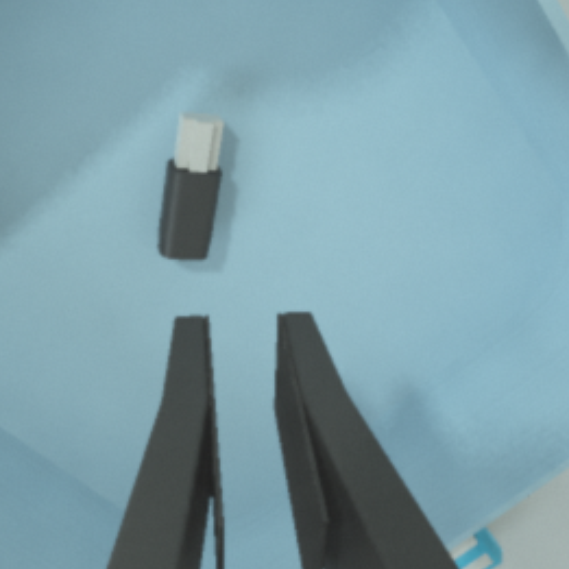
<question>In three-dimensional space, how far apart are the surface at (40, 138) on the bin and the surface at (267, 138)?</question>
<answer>The distance from the surface at (40, 138) on the bin to the surface at (267, 138) is 7 cm.</answer>
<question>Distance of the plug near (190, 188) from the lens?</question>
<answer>The depth of the plug near (190, 188) is 19 cm.</answer>
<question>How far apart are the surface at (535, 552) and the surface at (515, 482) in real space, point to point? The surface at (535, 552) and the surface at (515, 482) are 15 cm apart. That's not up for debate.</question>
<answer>A straight line from the surface at (535, 552) to the surface at (515, 482) would be 15 cm long.</answer>
